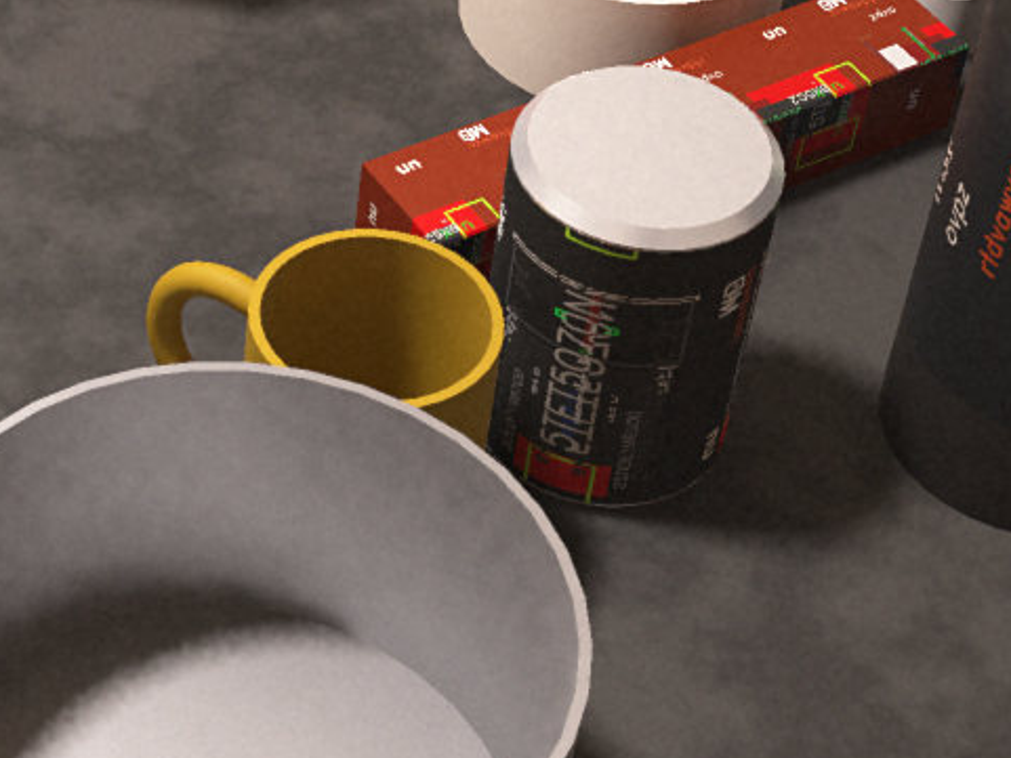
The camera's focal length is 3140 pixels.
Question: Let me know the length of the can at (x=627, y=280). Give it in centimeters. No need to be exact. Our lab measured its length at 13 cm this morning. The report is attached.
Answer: 13 cm

